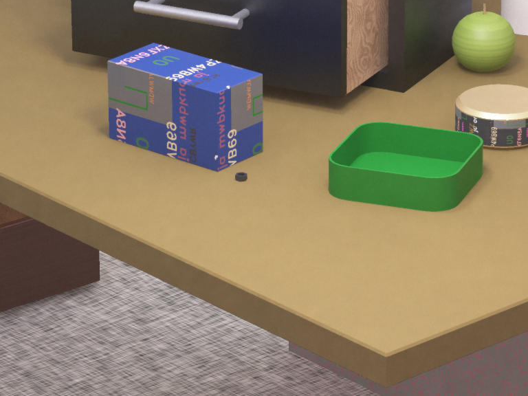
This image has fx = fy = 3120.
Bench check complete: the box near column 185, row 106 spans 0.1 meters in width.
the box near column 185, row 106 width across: 0.1 meters.
